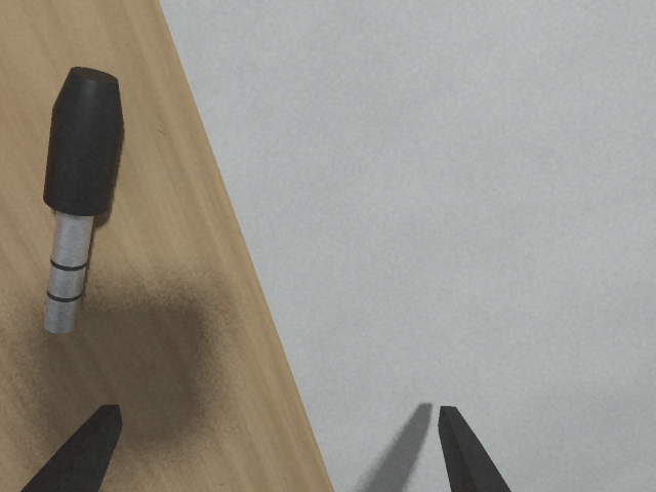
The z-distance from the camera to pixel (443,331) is 4.6 in.
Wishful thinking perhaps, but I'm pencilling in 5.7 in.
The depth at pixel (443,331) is 4.6 in.
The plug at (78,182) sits 3.5 in from the camera.
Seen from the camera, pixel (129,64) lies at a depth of 3.5 in.
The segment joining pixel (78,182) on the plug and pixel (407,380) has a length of 3.2 in.
